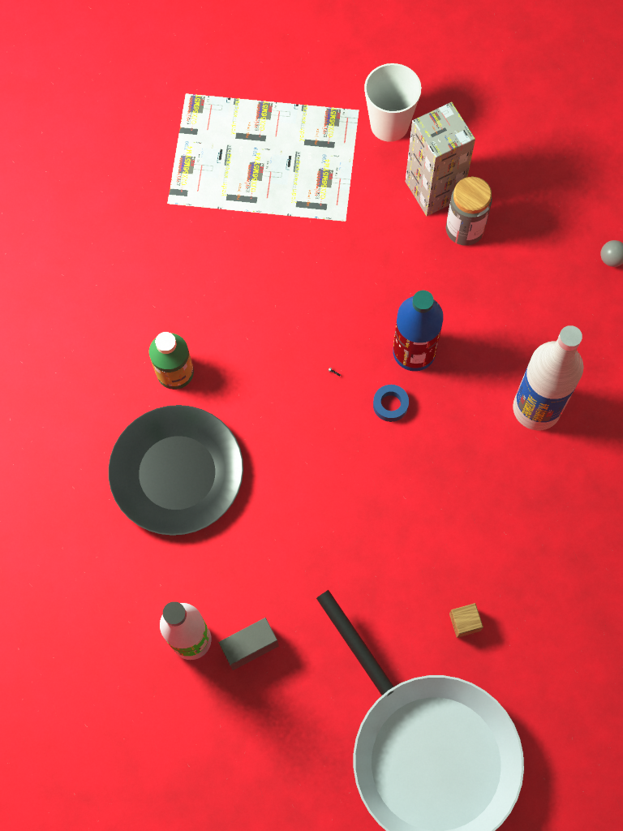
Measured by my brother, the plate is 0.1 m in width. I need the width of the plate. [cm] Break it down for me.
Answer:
Real size: about 10.0 cm (as stated)
No estimate is needed, so the answer is 10.0 cm.
